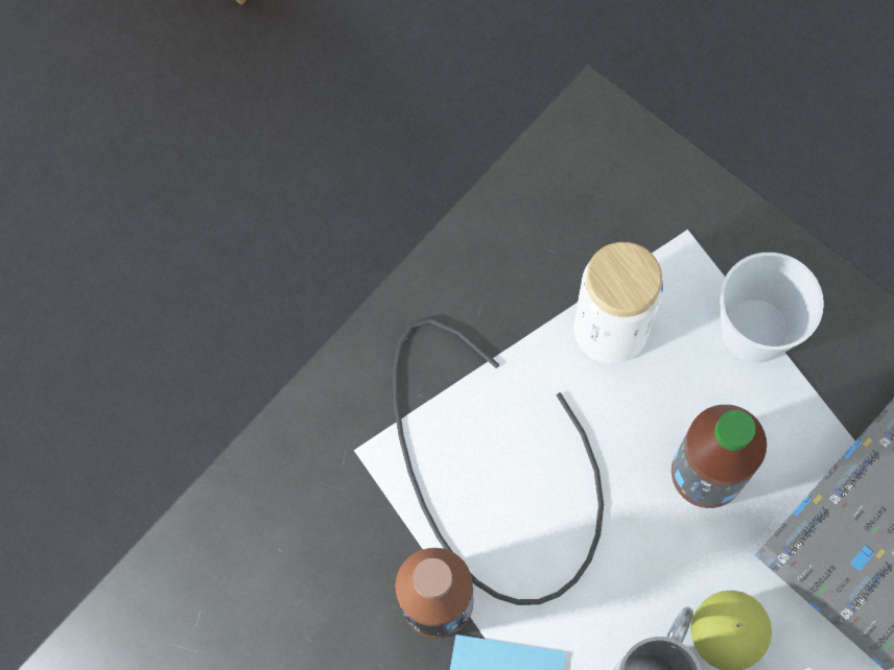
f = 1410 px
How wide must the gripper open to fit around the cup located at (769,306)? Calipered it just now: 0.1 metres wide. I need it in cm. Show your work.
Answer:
Actual size ≈ 10.0 cm (given)
There's nothing to calculate: the width is 10.0 cm.
